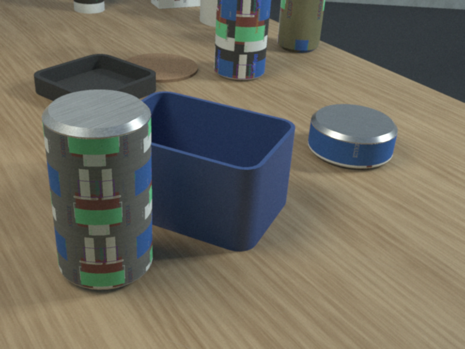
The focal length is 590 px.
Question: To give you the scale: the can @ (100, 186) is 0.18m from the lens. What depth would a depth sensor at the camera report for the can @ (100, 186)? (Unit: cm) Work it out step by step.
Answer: Depth = 18.0 cm, as given
No estimate is needed, so the answer is 18.0 cm.
